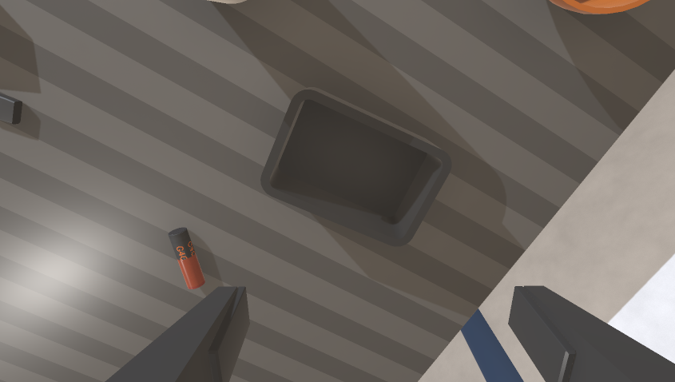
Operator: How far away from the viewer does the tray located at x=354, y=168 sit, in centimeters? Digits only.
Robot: 27
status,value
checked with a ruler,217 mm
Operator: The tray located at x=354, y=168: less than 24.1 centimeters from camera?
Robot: yes
